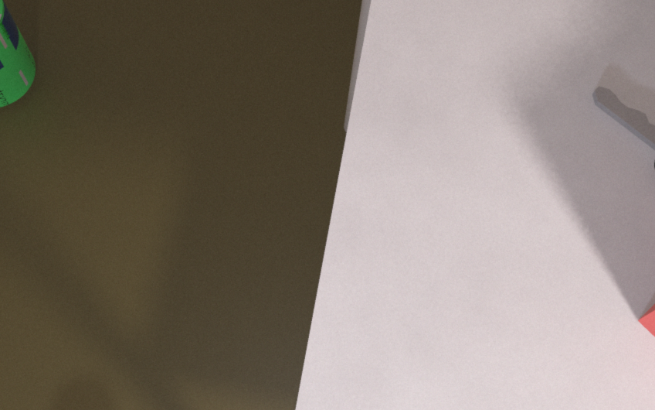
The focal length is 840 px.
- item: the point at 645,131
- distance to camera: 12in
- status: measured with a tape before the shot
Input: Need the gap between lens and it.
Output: 12in
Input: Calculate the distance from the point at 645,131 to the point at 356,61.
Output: roughly 12.7in
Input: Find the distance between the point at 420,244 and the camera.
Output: roughly 11.4in
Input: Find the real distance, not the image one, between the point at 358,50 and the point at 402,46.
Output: roughly 10.9in
